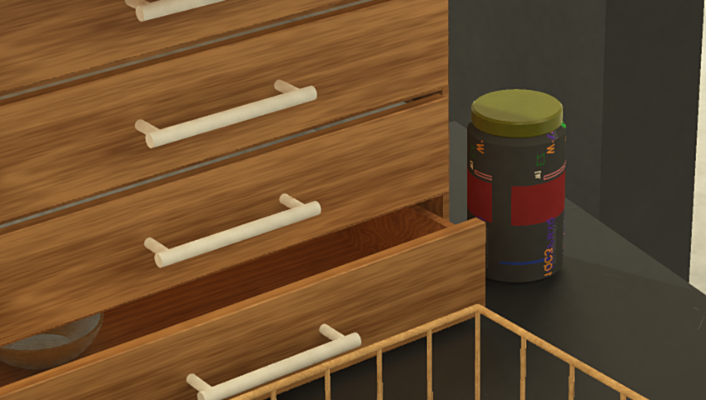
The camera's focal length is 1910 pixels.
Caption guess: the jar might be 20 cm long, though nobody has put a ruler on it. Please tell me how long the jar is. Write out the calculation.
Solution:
Depth: about 163.4 cm
Endpoints: (516, 89), (516, 284)
Size in the image = 284 - 89 = 195 px
Physical size = depth * size in the image / focal length = 163.4 * 195 / 1910 = 16.7 cm
